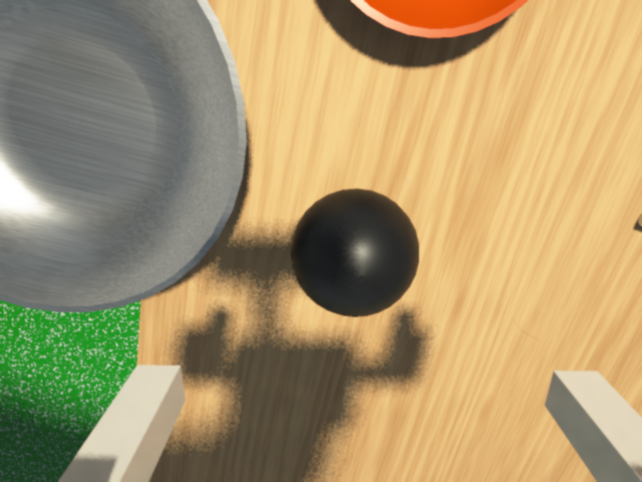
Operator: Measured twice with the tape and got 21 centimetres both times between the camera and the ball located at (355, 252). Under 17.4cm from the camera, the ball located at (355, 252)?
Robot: no
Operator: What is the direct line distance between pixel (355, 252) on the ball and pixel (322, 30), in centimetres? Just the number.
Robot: 14
